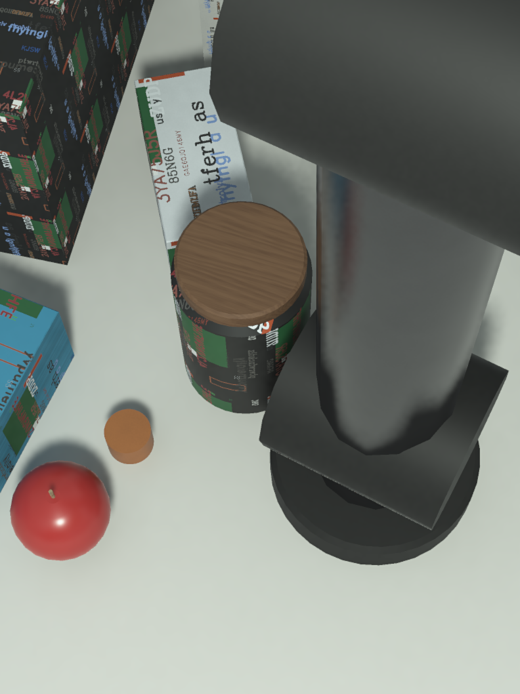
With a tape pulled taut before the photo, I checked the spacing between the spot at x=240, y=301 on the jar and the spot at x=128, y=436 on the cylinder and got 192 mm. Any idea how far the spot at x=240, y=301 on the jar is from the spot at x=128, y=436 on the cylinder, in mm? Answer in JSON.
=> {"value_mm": 192}
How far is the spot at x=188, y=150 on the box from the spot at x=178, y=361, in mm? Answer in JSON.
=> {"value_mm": 183}
